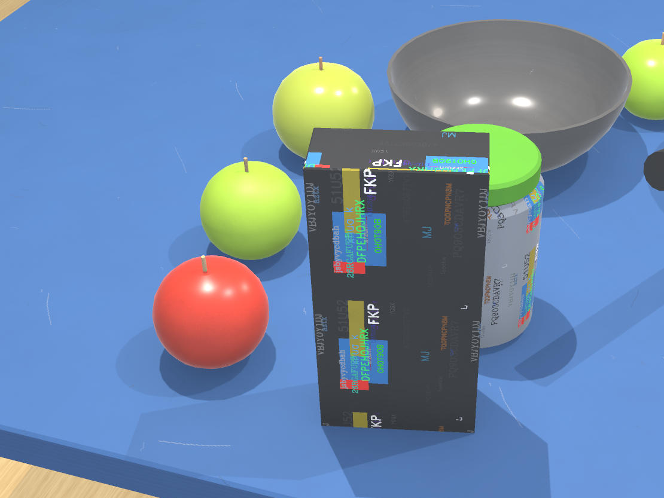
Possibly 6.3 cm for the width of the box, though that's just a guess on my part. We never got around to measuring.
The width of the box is 8.7 cm.
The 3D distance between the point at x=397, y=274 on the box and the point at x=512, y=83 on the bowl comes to 39.5 cm.
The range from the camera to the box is 52.2 cm.
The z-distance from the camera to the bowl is 87.1 cm.
